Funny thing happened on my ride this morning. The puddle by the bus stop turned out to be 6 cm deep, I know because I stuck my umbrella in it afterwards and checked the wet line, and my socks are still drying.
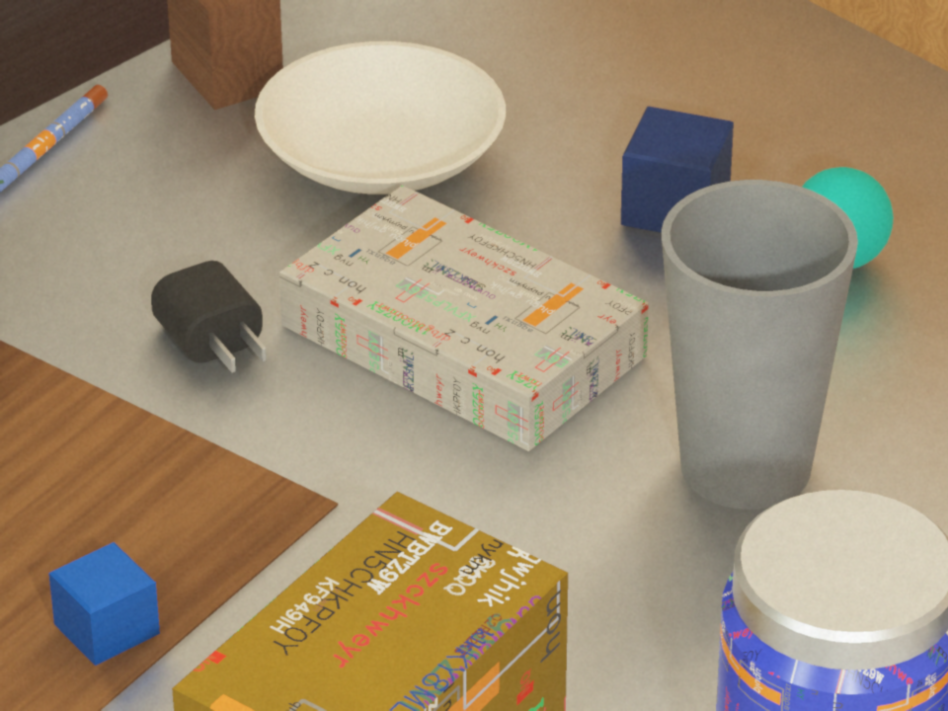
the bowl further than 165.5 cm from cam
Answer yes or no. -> No.
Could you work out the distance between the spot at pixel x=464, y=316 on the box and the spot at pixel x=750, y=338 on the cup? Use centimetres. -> About 14.3 cm.
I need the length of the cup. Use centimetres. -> About 11.6 cm.
